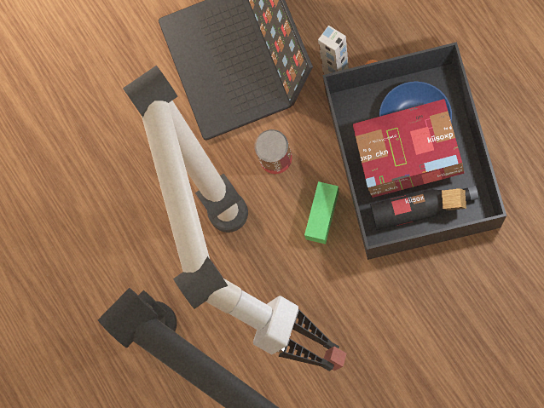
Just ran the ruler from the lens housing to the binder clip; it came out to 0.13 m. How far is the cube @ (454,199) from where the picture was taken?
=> 2.37 m.
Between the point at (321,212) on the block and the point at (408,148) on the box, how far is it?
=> 0.23 m.
